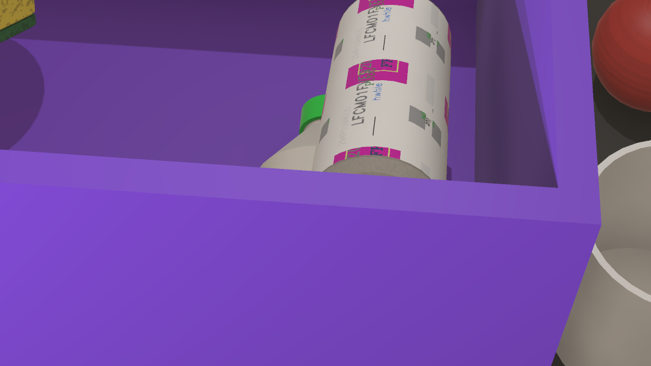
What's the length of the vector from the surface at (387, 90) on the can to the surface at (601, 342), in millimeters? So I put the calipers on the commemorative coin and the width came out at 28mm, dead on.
Close to 140mm.
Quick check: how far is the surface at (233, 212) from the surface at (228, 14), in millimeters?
The distance is about 347mm.
